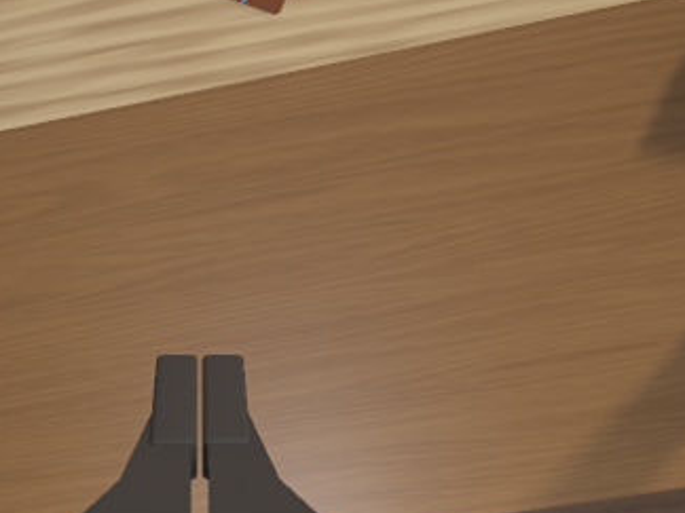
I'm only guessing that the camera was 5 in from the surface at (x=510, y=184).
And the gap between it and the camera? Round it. Roughly 17 in from the viewpoint.
